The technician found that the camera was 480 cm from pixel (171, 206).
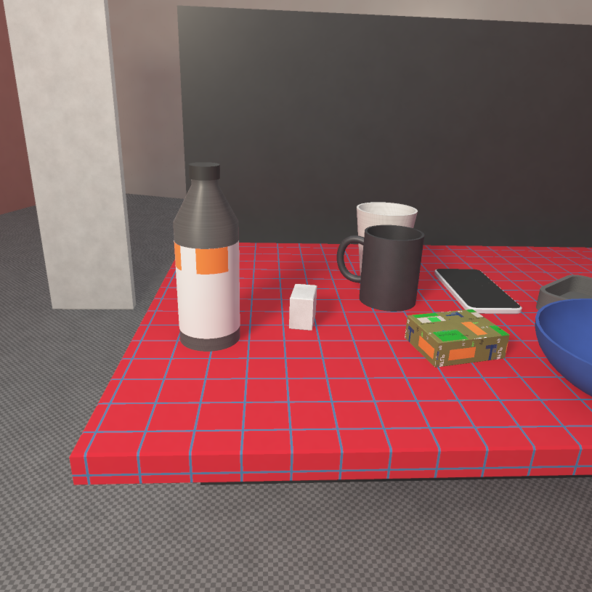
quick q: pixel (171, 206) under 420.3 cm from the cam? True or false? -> false
